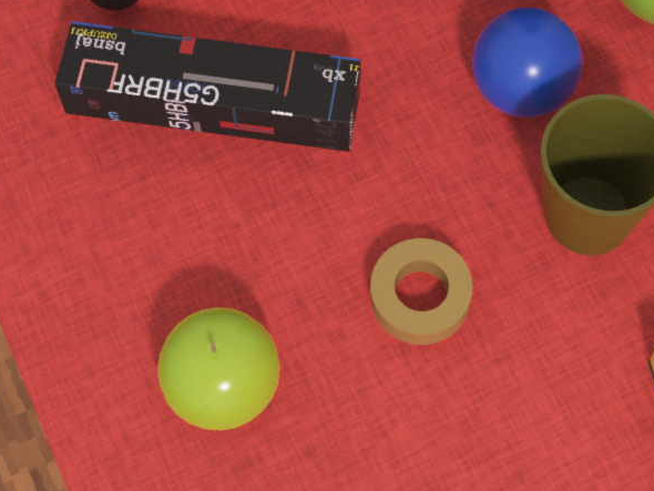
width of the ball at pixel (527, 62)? roughly 6.6 cm
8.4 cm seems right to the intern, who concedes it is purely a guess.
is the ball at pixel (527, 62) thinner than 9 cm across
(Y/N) Y
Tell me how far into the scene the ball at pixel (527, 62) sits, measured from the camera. roughly 91.9 cm
